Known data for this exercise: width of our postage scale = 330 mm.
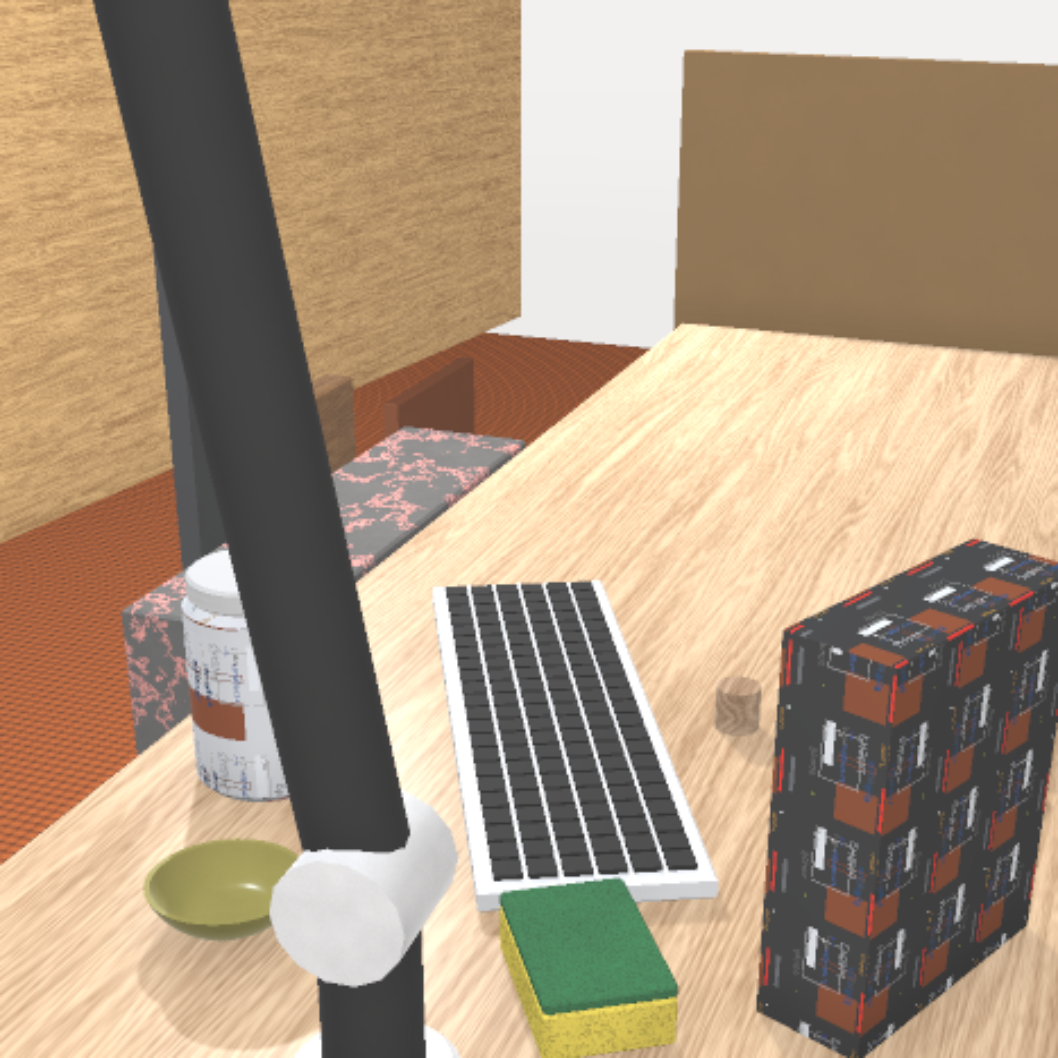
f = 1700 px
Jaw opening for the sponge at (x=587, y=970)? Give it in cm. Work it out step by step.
Distance ≈ 81.2 cm
Edge pixels: (512, 978), (662, 957)
Apparent span = √((662 − 512)² + (978 − 957)²) = 151 px
Actual span = distance × apparent span ÷ focal length = 81.2 × 151 ÷ 1700 = 7.2 cm
